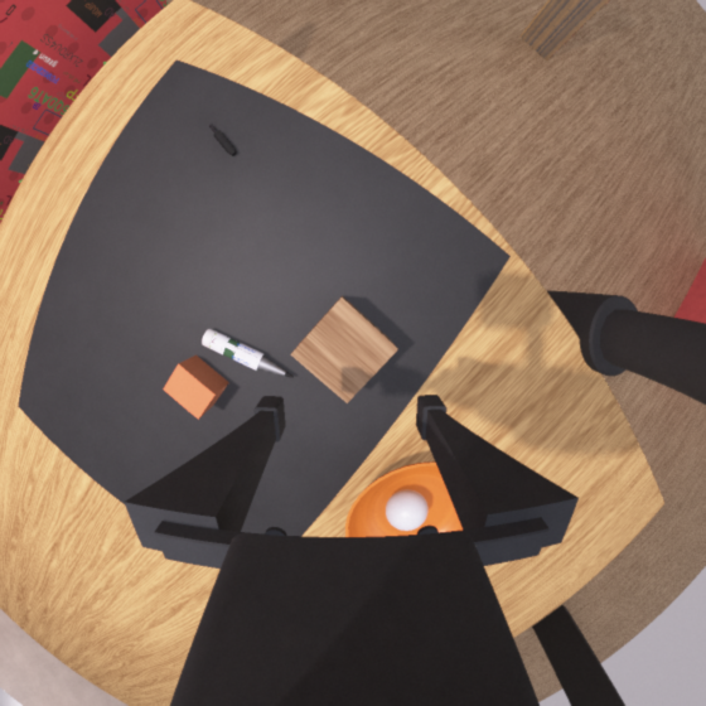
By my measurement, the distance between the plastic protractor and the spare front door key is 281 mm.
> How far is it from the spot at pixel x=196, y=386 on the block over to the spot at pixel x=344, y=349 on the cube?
134 mm
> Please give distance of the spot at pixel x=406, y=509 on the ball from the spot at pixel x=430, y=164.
324 mm
